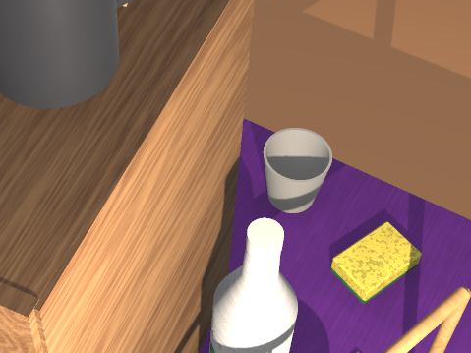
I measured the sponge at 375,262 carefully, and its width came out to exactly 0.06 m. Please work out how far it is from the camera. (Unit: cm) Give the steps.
Physical size = 6.0 cm (from the question)
Edge pixels: (360, 239), (391, 283)
Apparent size = √((391 − 360)² + (283 − 239)²) = 54 px
Focal length ≈ 960 px
Depth = focal length × physical size ÷ apparent size = 960 × 6.0 ÷ 54 = 106.7 cm
